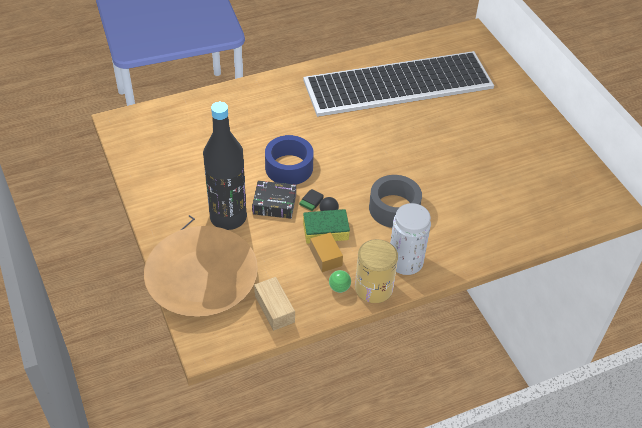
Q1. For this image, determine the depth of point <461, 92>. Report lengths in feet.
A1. 6.7 feet

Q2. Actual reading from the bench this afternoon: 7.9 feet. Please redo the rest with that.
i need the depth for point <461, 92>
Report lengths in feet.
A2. 7.9 feet

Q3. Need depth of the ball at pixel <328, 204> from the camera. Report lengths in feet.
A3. 6.8 feet

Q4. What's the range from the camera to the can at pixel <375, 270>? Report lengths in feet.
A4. 6.1 feet

